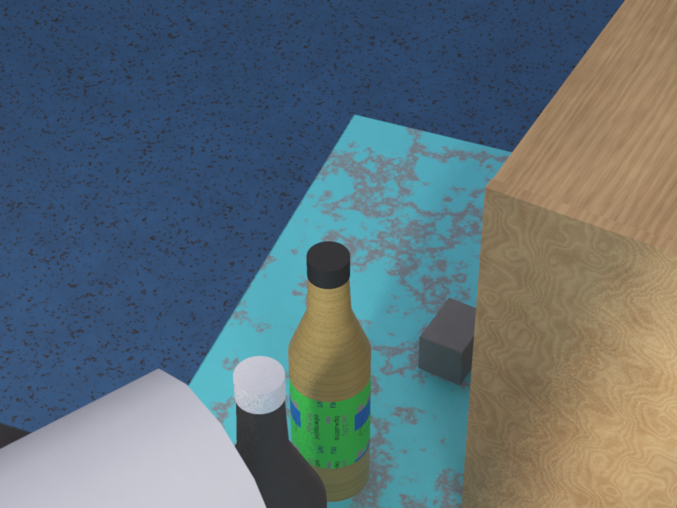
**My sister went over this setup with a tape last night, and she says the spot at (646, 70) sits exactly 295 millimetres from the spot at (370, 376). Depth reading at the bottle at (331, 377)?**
1163 millimetres

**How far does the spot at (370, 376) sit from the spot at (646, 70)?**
295 millimetres

